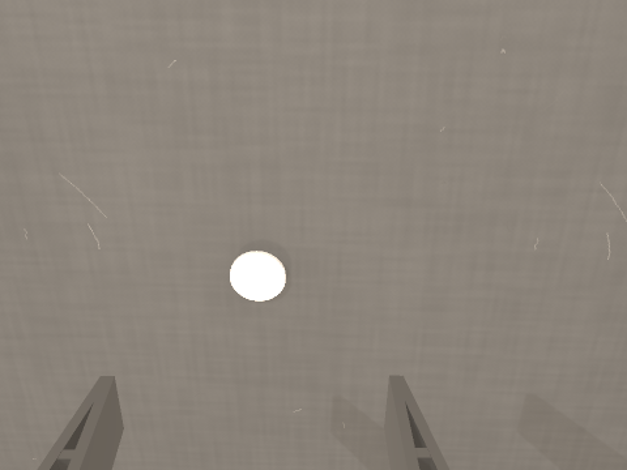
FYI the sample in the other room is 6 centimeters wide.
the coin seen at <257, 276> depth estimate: 20 centimeters
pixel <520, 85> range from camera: 17 centimeters
